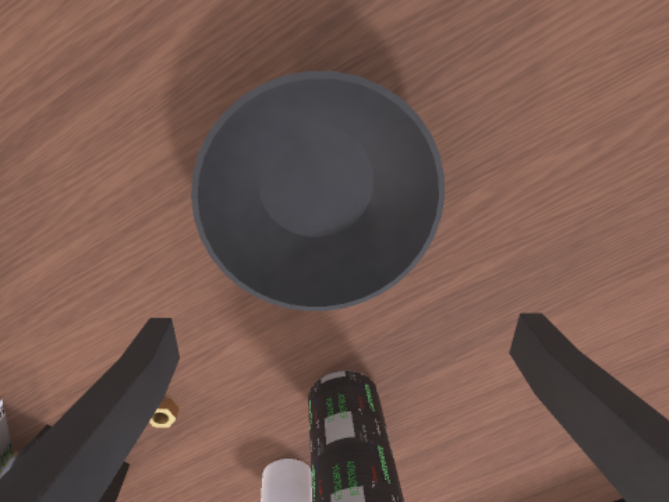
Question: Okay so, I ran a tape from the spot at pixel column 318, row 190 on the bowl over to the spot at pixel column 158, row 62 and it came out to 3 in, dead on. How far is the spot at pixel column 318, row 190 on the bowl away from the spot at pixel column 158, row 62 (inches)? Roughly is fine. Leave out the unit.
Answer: 3

